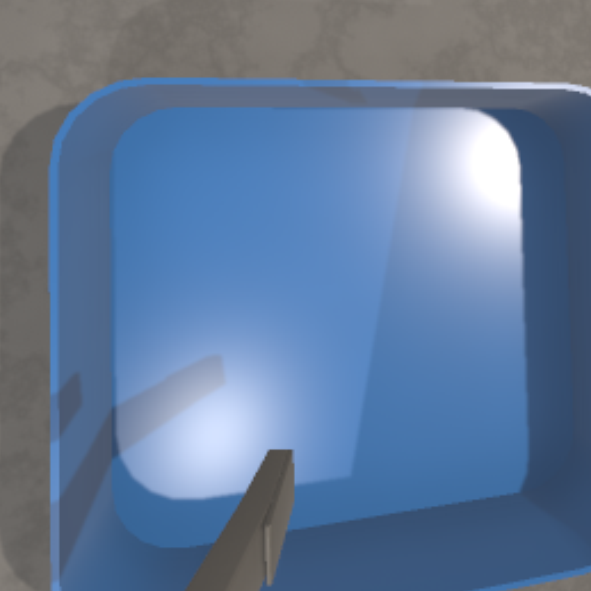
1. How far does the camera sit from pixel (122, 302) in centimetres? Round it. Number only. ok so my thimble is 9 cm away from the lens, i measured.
32
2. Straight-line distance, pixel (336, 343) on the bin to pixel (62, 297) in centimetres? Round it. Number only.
13
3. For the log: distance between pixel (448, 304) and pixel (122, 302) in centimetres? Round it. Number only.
17
